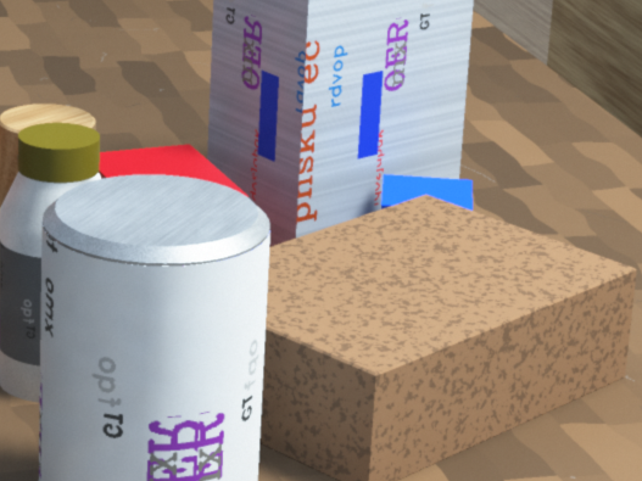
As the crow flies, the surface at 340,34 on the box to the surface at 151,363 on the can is 11 inches.
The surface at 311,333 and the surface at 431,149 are 9 inches apart.
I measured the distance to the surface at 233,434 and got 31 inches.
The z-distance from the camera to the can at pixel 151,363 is 30 inches.
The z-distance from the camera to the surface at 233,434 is 31 inches.
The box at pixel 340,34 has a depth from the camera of 40 inches.
